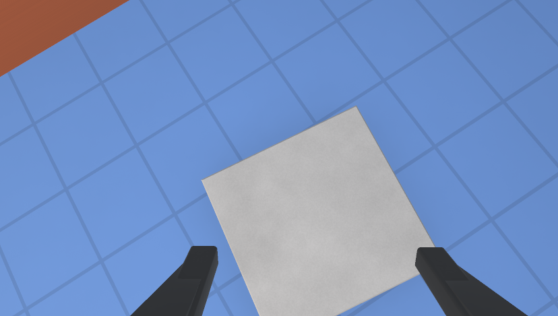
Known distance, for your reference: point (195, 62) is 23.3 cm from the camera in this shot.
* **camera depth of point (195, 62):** 23.3 cm
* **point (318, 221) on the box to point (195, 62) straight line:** 14.2 cm
